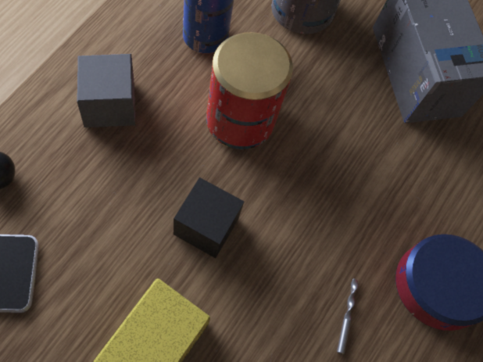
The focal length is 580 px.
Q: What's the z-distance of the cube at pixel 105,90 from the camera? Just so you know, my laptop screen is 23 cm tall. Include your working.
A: Real span ≈ 5.7 cm
Edge pixels: (78, 91), (134, 89)
Span in pixels = √((134 − 78)² + (91 − 89)²) = 56 px
Distance = focal length × real span ÷ span in pixels = 580 × 5.7 ÷ 56 = 59.0 cm
